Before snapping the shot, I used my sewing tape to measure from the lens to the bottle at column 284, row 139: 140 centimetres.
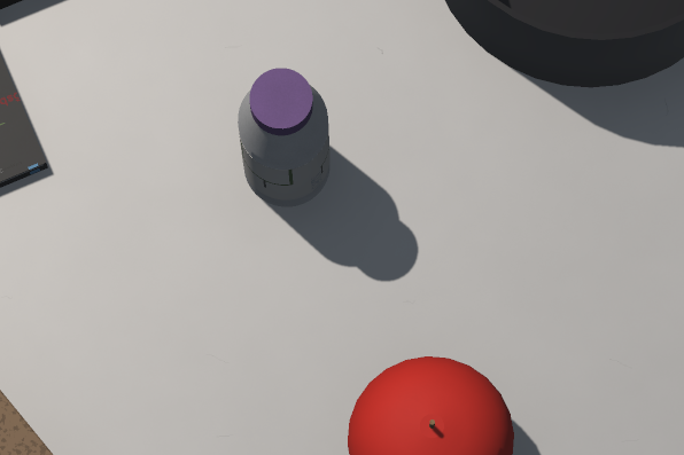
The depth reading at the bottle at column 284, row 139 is 140 centimetres.
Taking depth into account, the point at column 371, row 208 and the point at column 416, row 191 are 2 centimetres apart.
